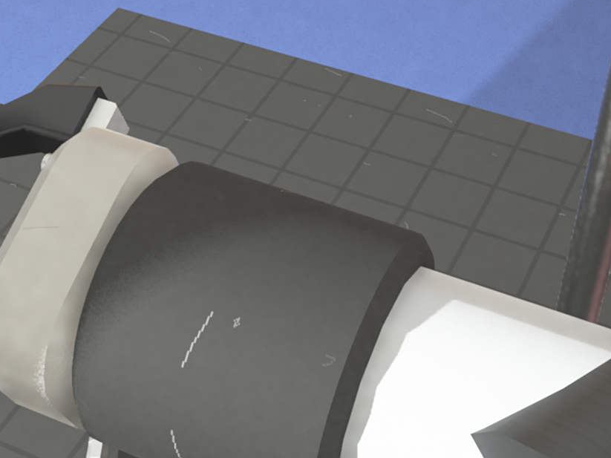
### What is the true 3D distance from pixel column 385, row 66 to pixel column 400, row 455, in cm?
207.8 cm.

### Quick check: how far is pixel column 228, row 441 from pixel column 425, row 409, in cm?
4.2 cm.

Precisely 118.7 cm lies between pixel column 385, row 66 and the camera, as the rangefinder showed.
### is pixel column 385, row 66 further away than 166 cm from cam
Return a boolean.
False

